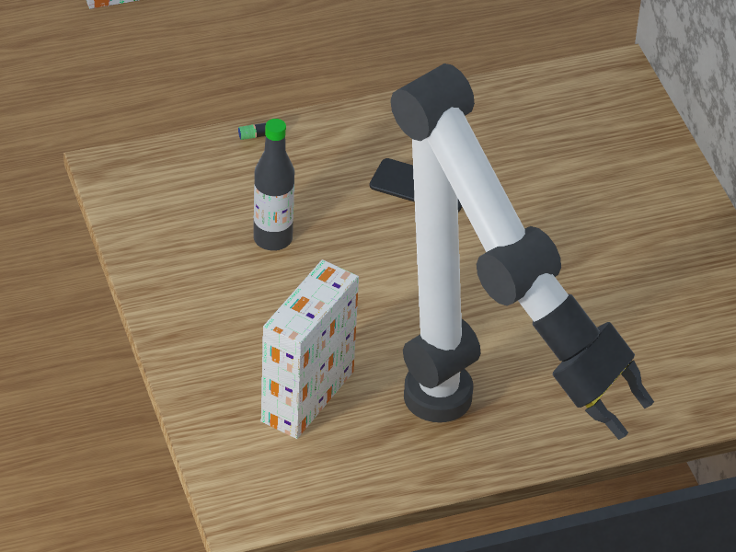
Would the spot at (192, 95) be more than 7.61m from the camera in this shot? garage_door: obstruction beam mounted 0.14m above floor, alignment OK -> no
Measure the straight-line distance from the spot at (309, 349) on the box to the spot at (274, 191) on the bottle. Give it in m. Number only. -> 0.36
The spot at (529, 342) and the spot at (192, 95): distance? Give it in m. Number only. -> 1.45
